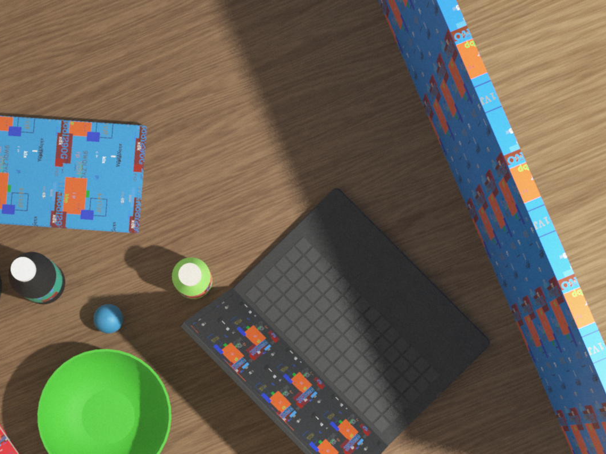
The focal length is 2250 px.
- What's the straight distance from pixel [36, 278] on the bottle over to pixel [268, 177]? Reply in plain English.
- They're about 0.38m apart.
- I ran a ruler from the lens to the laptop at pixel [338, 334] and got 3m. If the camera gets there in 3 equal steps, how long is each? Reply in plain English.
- That comes to 1m.
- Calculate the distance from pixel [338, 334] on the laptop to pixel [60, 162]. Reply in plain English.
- Straight line: 0.44m.
